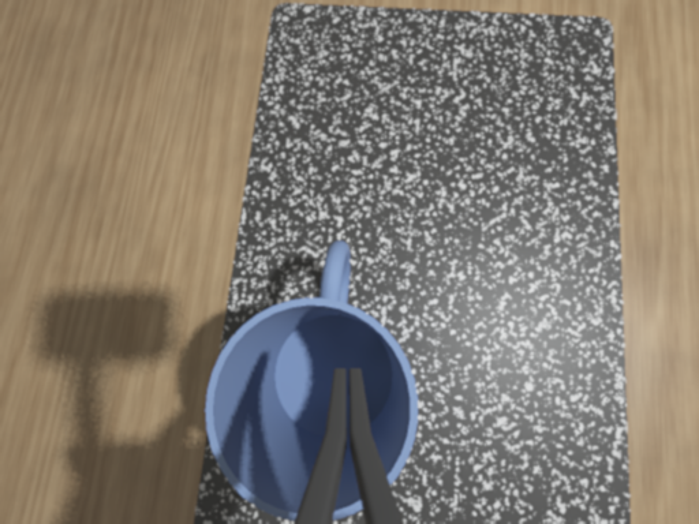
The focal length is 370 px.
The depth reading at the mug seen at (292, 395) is 255 millimetres.
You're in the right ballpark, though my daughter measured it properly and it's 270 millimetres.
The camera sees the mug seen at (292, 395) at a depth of 270 millimetres.
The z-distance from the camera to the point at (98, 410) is 280 millimetres.
